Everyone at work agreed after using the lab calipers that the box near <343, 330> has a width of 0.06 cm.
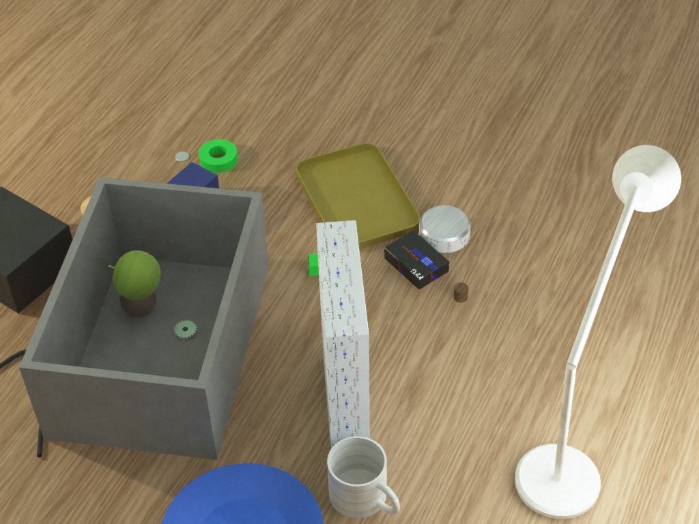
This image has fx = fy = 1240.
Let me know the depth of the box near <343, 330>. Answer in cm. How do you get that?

0.06 cm can't be right, so I'll go by the picture.
Real size ≈ 5.8 cm
Edges: (322, 335), (368, 333)
Apparent size = √((368 − 322)² + (335 − 333)²) = 46 px
Depth = focal length × real size / apparent size = 1240 × 5.8 / 46 = 156.3 cm
